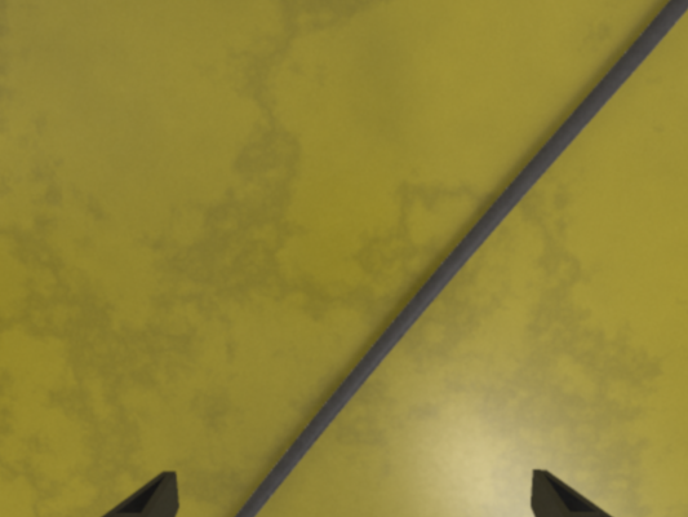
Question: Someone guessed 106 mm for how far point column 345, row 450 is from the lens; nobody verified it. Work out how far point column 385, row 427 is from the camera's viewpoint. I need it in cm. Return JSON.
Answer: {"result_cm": 23.7}

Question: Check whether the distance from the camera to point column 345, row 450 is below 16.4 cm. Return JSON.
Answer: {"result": false}

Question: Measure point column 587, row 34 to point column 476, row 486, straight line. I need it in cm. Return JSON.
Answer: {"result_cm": 18.4}

